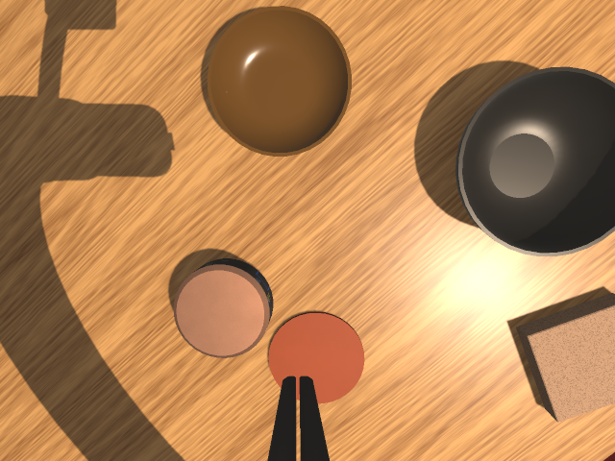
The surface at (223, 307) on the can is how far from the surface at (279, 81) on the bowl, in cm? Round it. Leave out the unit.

20

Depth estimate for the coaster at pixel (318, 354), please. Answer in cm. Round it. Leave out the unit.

39

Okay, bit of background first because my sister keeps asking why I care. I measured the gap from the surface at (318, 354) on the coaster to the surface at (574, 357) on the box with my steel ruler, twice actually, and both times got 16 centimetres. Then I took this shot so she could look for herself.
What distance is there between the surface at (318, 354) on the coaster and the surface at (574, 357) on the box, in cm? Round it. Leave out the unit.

16

